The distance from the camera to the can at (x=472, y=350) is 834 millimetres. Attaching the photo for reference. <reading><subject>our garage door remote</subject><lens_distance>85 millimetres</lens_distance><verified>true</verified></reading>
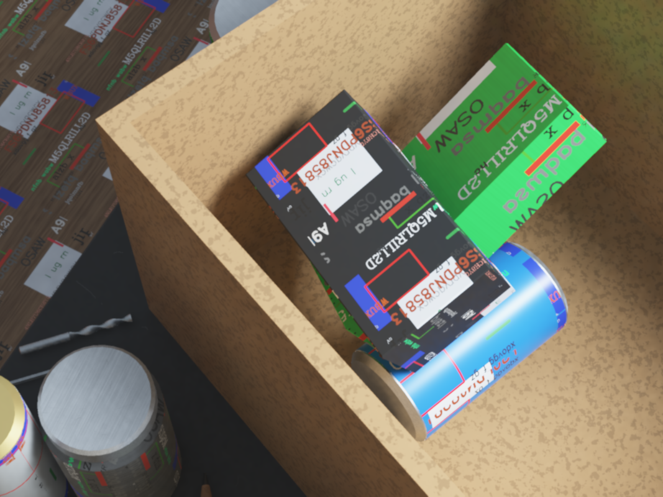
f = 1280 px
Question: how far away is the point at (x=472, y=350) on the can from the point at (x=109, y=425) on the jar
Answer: approx. 243 millimetres

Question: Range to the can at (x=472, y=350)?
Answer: 834 millimetres

